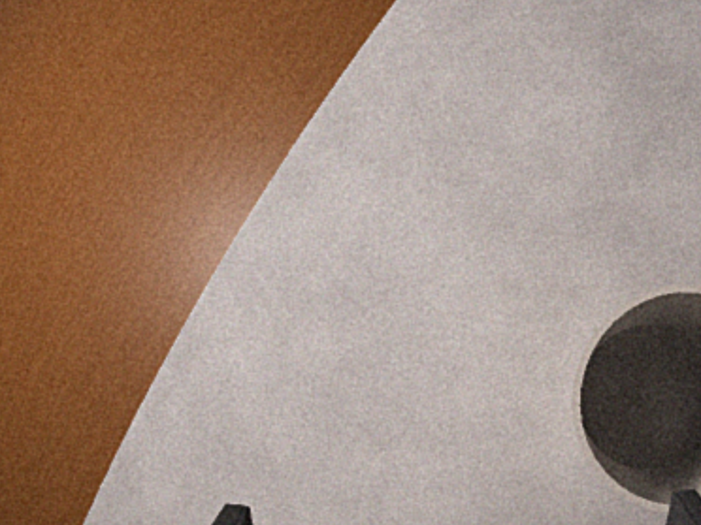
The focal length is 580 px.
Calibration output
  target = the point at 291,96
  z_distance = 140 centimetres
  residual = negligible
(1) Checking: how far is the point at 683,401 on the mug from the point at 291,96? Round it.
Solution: I get 127 centimetres.
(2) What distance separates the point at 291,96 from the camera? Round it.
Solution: The depth is 140 centimetres.
